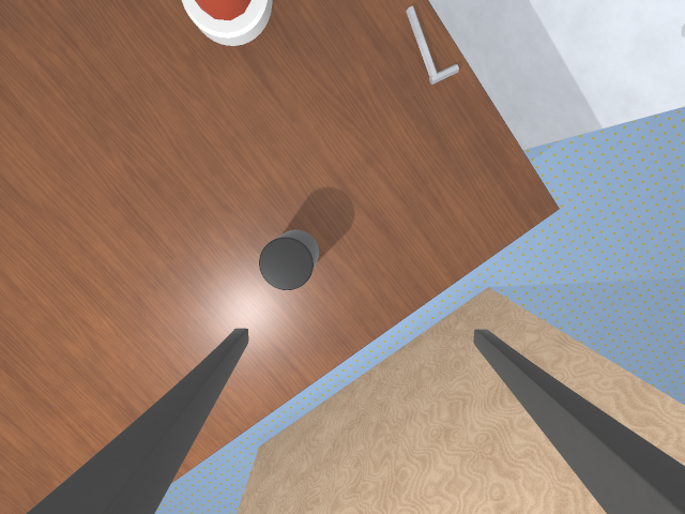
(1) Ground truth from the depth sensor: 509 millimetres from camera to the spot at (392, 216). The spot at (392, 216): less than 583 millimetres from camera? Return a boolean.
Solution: true
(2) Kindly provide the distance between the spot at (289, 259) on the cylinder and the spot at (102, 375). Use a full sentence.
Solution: As the crow flies, the spot at (289, 259) on the cylinder to the spot at (102, 375) is 451 millimetres.
